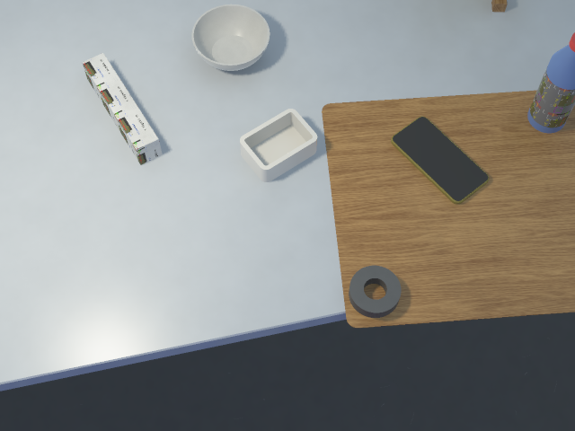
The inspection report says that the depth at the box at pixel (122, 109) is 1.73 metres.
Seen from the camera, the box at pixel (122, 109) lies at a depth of 1.73 metres.
